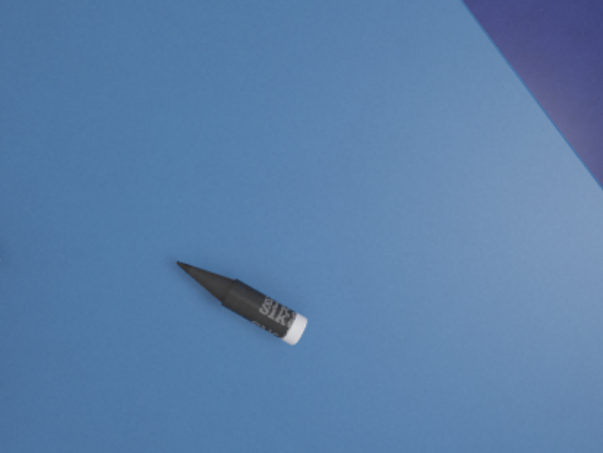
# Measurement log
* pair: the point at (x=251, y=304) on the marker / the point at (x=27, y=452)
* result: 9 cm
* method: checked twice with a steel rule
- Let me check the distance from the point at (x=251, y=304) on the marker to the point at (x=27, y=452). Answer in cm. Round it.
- 9 cm
